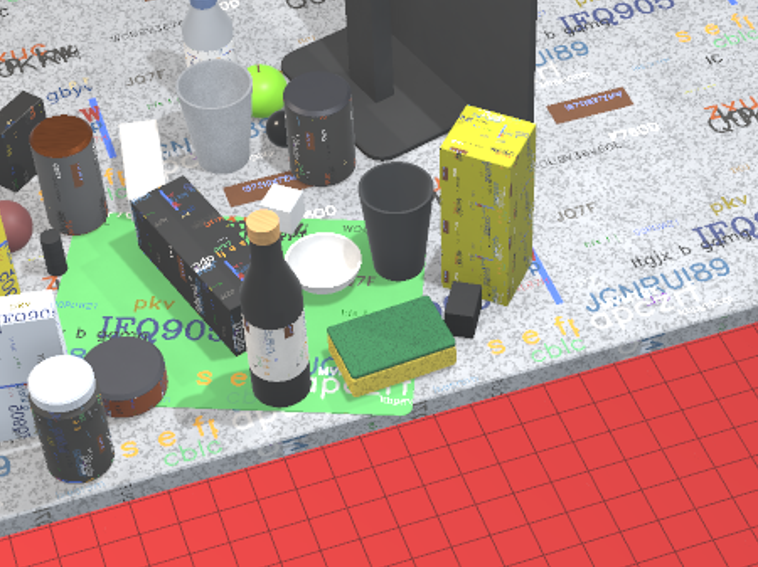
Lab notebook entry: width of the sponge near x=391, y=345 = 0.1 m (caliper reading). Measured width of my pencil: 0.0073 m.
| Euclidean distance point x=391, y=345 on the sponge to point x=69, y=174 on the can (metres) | 0.49 |
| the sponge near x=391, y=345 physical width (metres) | 0.1 |
